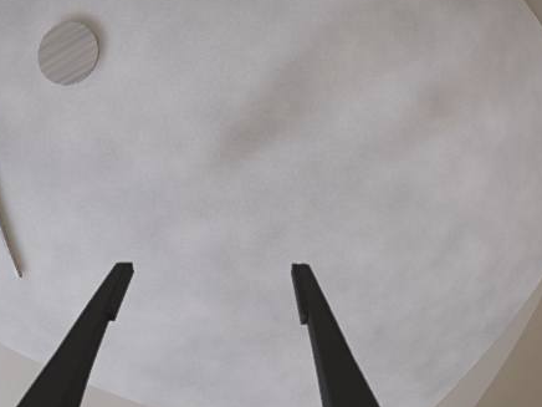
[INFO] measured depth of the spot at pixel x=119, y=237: 0.139 m
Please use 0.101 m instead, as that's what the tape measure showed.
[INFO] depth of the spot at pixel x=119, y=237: 0.101 m
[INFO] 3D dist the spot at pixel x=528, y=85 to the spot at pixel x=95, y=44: 0.148 m
